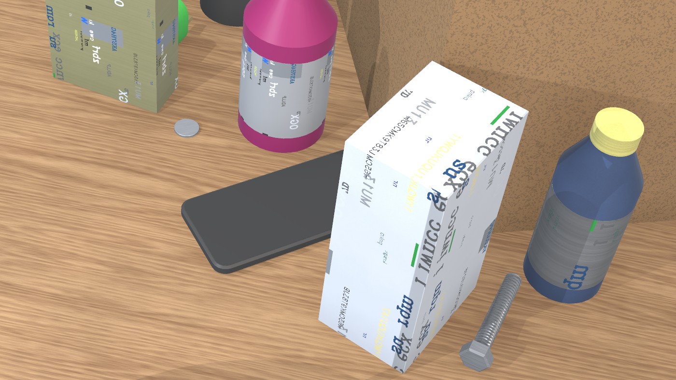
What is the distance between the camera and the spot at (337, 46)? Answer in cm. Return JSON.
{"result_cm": 94.3}
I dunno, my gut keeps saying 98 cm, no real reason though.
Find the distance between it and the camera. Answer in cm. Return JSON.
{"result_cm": 94.3}
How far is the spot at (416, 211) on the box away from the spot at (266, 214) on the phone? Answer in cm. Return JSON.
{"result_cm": 19.3}
